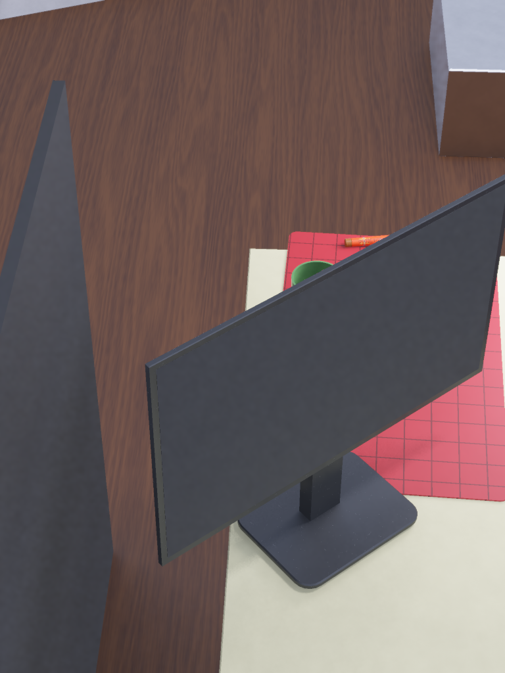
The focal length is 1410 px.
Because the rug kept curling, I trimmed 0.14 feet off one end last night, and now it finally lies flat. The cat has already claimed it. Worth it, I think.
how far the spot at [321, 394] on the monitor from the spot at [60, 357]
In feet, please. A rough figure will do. The distance is about 2 feet.
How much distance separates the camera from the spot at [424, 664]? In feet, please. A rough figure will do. Roughly 6 feet from the viewpoint.
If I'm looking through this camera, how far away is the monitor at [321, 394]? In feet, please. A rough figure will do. 6 feet from the camera.
